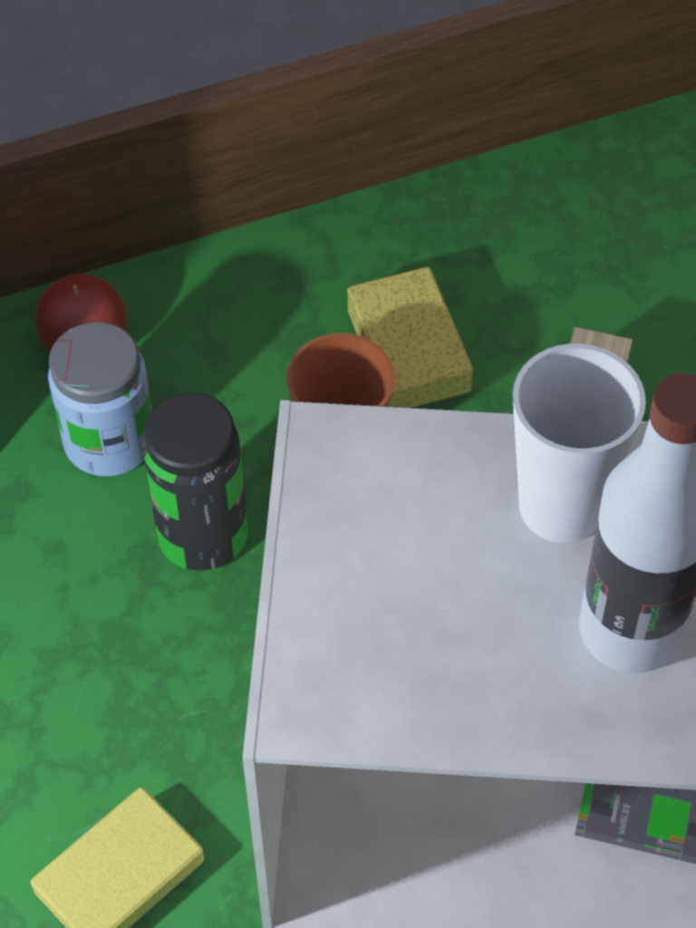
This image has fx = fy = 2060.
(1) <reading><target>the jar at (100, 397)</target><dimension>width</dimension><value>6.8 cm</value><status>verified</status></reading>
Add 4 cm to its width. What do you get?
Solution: Going by the figure you gave, it's 10.8 cm.
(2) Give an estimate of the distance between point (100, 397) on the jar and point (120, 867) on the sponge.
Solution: Straight line: 33.3 cm.
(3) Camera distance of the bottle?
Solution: Depth: 104 cm.
